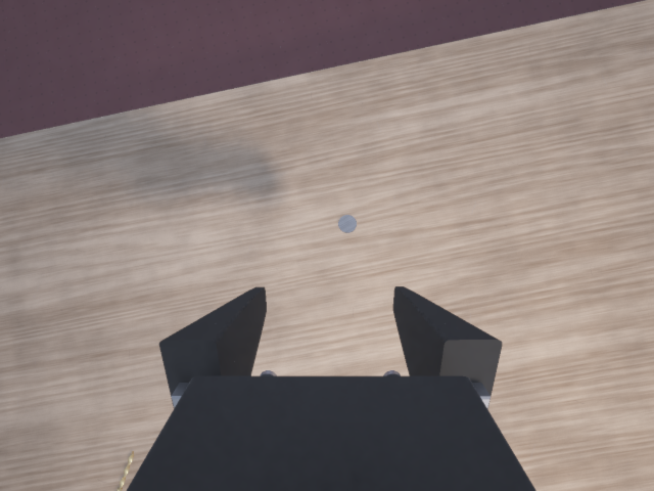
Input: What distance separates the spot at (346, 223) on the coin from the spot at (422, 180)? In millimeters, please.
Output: 98
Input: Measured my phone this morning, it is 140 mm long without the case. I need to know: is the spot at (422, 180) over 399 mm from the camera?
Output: no
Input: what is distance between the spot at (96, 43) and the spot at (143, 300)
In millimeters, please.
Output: 1525
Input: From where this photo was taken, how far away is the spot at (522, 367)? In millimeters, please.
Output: 308
